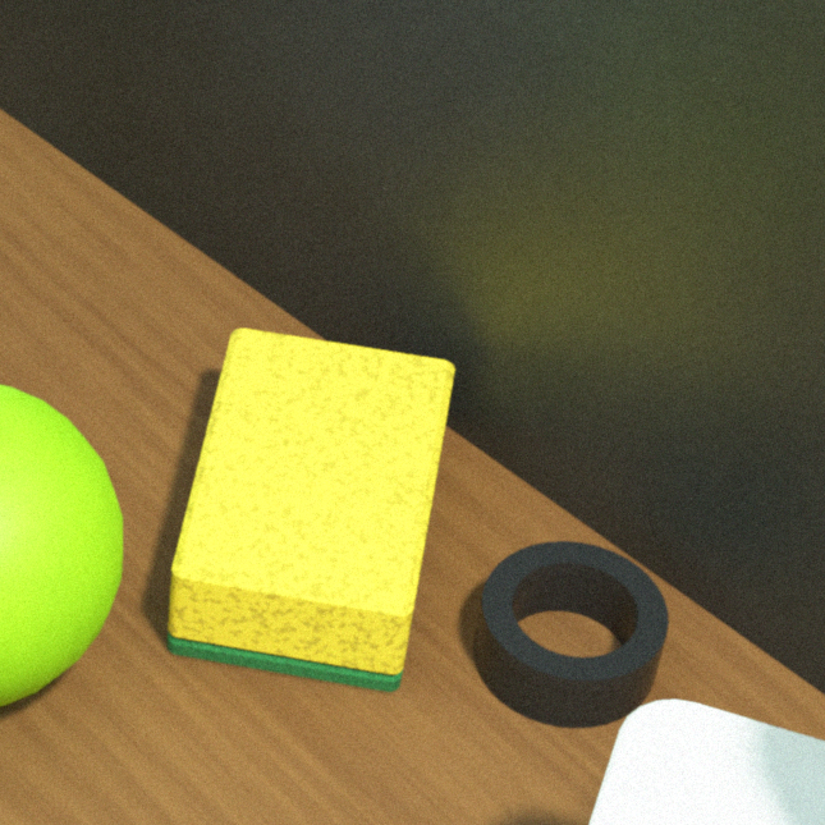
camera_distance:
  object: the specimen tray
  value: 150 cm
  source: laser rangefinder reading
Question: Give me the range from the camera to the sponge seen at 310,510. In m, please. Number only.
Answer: 0.74

